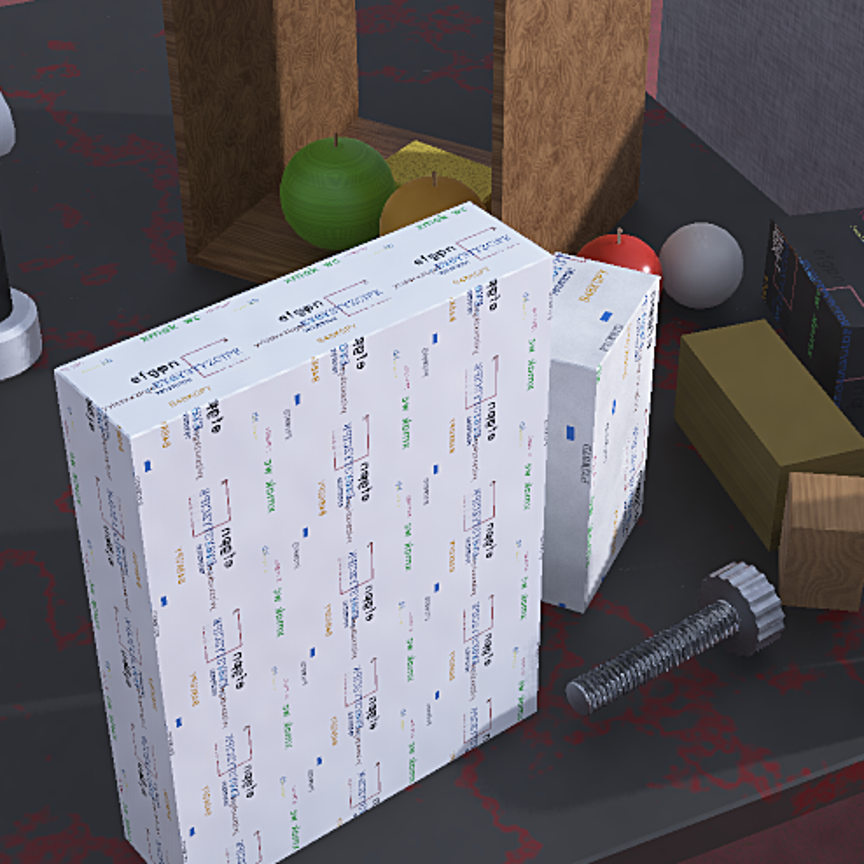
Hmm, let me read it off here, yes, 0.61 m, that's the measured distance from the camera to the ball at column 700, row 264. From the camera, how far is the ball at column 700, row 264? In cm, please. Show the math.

Distance ≈ 61.0 cm (as stated)
There's nothing to calculate: the depth is 61.0 cm.
